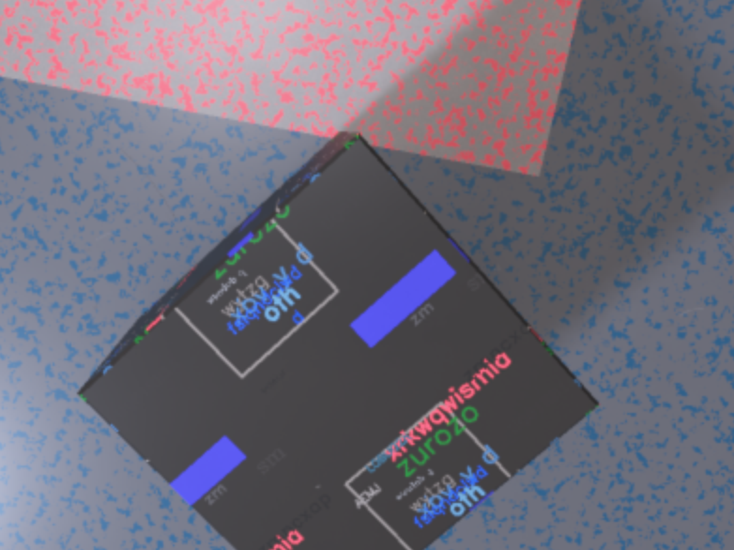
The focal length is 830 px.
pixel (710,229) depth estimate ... 23.4 centimetres
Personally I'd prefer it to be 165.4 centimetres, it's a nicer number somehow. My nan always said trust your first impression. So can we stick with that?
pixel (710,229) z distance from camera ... 23.4 centimetres
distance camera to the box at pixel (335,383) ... 16.1 centimetres
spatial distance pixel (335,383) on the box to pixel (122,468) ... 10 centimetres
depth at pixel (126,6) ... 21 centimetres
